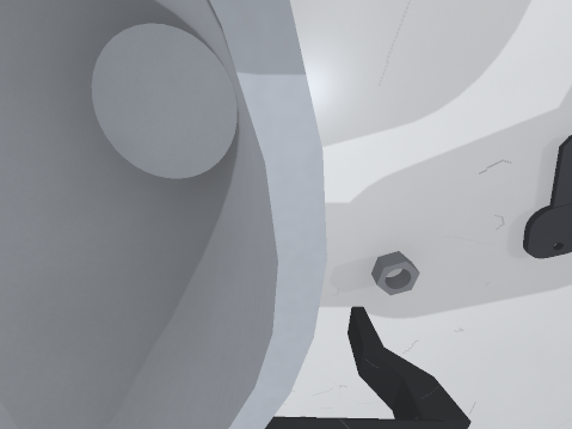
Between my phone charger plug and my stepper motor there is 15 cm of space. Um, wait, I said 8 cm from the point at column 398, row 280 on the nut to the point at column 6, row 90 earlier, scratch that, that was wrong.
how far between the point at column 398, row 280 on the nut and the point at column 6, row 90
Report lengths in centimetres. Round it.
15 cm
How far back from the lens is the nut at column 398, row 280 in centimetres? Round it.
14 cm
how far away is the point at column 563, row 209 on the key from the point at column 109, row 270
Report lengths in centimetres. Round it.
16 cm
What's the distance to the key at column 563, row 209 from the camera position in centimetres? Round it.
12 cm
